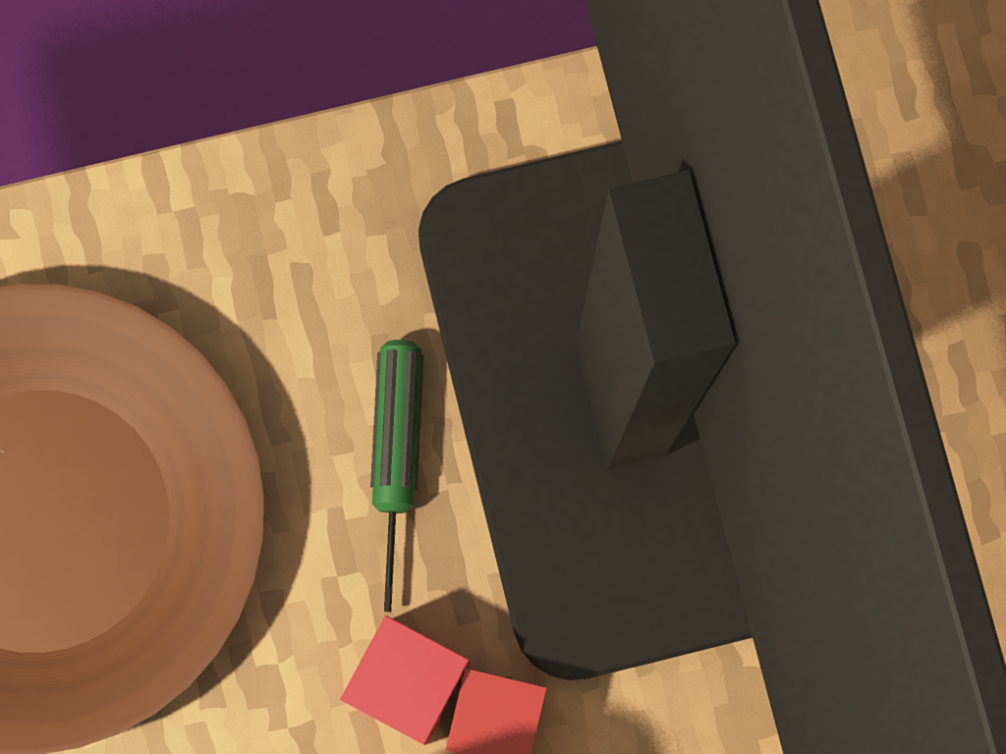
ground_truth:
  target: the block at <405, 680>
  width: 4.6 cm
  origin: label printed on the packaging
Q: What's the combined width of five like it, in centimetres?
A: 23 cm
